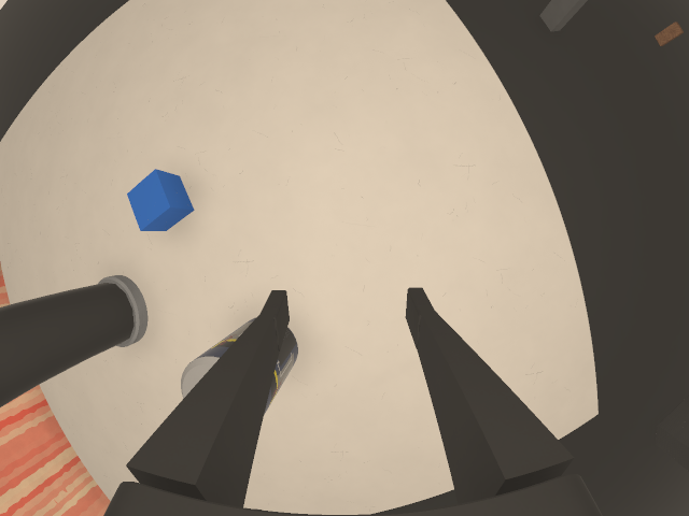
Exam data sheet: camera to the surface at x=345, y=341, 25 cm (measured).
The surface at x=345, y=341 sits 25 cm from the camera.
